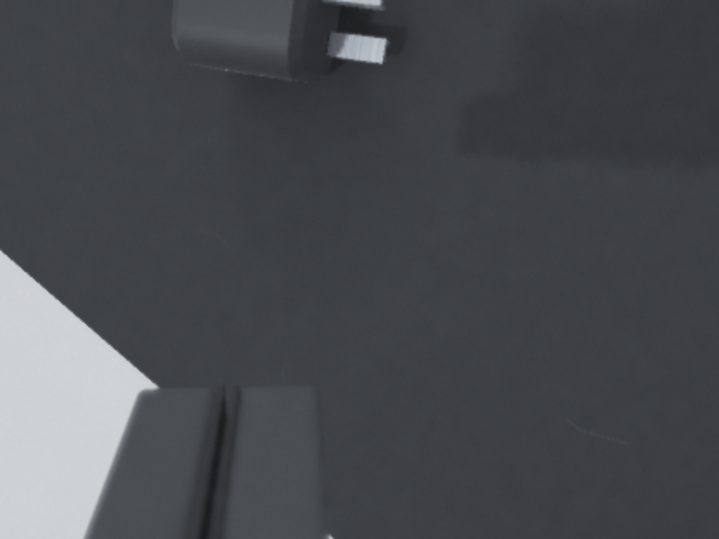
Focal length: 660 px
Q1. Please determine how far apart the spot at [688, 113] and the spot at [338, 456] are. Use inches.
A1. 5.8

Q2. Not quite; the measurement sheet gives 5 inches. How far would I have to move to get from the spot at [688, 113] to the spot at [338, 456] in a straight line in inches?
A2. 5

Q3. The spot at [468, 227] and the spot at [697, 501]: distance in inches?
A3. 3.6

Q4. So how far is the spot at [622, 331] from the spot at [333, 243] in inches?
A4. 3

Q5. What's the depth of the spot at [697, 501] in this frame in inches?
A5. 7.1

